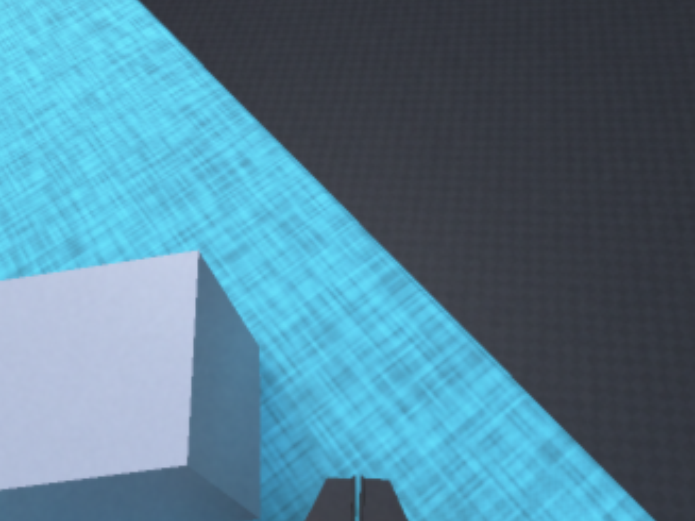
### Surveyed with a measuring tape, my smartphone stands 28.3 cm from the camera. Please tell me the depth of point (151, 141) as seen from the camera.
23.6 cm

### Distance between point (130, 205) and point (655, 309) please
91.6 cm

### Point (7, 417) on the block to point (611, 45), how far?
135.7 cm

